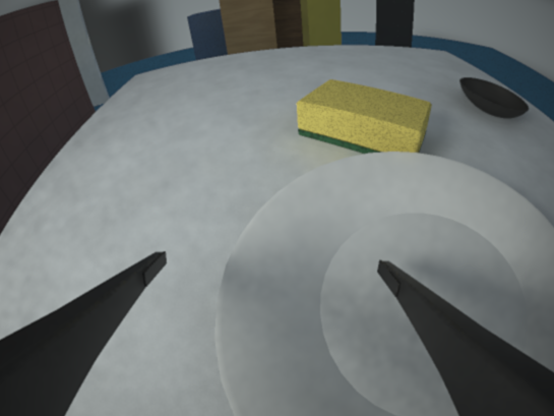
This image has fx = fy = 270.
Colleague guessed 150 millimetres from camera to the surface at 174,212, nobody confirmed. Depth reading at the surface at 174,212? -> 180 millimetres
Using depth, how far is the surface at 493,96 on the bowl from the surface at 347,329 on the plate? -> 377 millimetres
